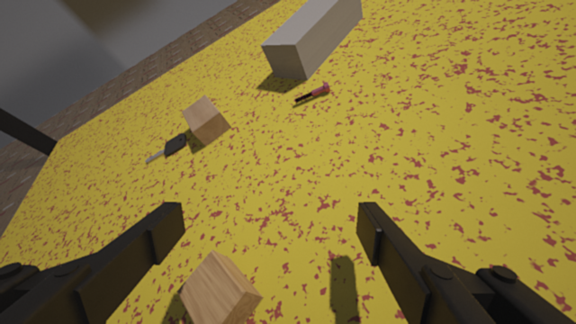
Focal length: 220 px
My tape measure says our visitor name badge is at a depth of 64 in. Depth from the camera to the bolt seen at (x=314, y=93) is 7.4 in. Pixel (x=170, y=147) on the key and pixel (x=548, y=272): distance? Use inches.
It comes to 10.5 in.
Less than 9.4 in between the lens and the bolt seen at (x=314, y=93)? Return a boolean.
true
